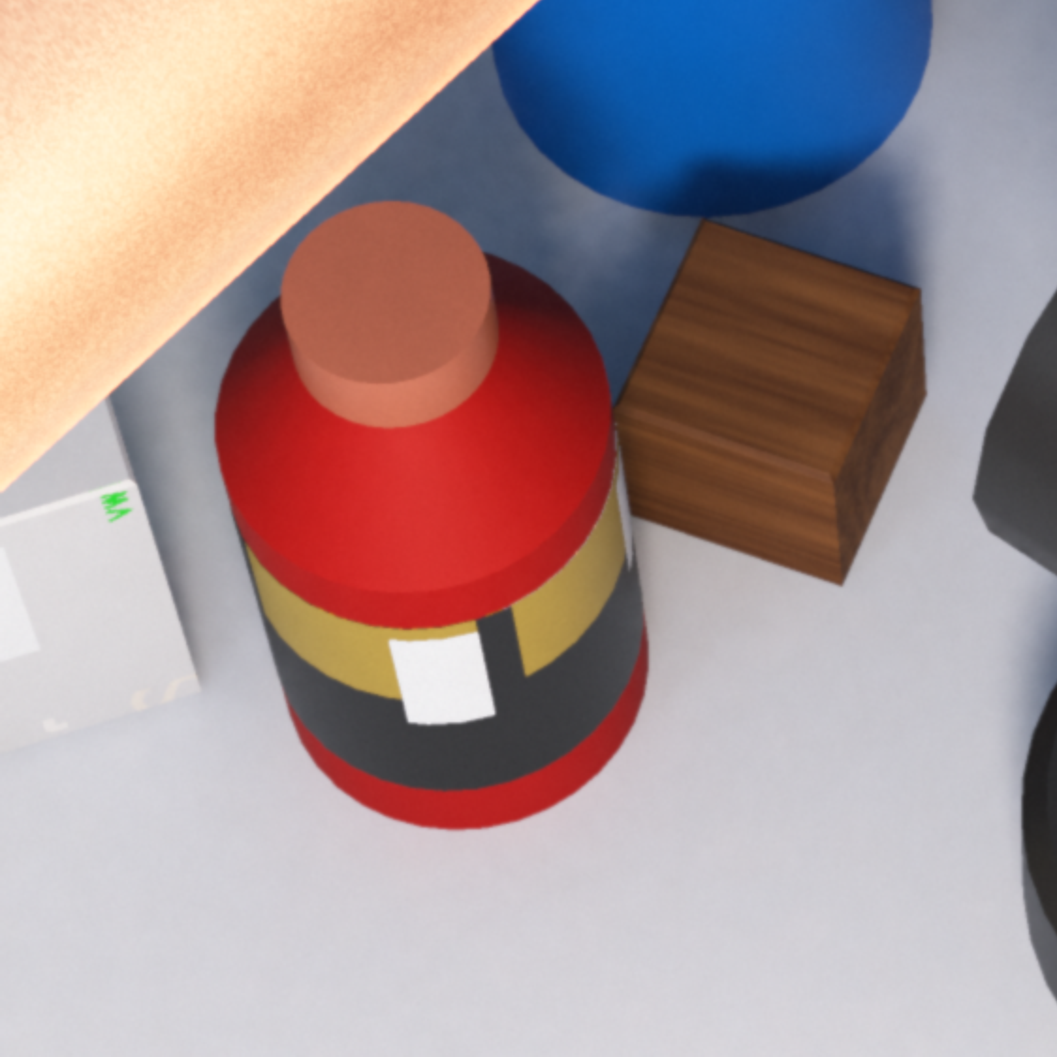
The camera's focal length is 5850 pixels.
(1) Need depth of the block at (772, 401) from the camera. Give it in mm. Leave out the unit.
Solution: 918
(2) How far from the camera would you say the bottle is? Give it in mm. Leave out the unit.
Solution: 847
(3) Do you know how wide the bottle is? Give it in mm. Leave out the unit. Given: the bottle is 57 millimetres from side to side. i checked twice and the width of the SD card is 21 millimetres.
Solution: 57
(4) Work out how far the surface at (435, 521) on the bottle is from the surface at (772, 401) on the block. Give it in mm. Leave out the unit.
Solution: 86
